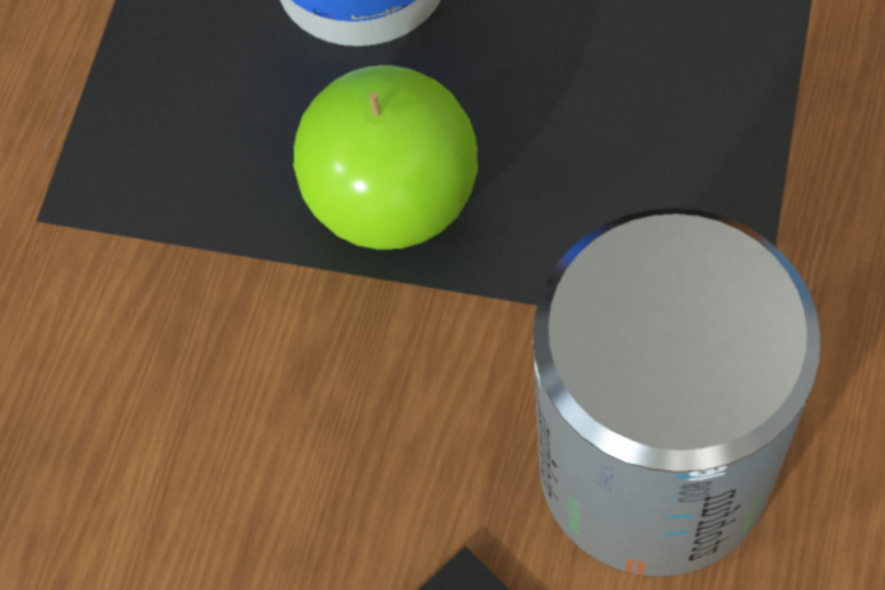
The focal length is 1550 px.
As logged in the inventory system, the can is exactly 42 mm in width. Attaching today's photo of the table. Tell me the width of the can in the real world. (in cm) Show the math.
Actual span ~ 4.2 cm (as stated)
So the width is 4.2 cm.
